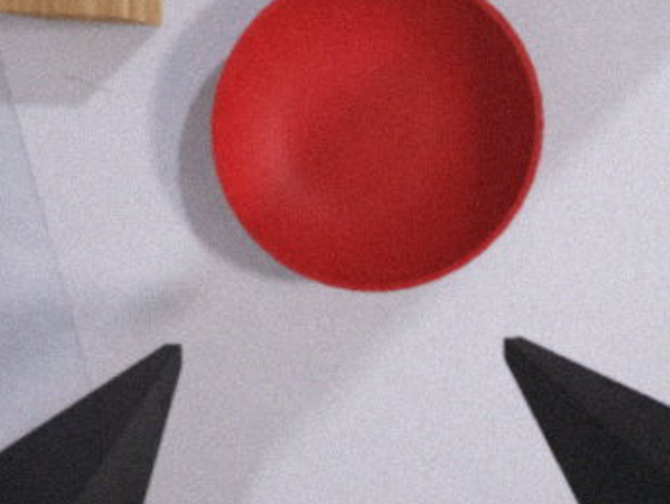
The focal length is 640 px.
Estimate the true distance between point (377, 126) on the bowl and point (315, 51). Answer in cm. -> 3.9 centimetres
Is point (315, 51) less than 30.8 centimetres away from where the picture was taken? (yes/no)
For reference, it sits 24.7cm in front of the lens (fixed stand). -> yes
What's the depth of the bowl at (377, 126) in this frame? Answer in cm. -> 25.8 centimetres
